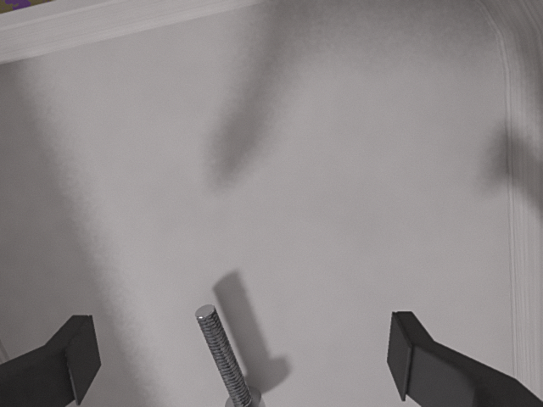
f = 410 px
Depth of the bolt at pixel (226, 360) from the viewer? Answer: About 0.191 m.
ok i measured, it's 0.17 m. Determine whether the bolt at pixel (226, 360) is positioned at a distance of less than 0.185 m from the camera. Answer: Yes.
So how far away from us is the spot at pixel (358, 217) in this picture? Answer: About 0.161 m.
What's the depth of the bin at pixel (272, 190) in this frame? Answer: About 0.158 m.
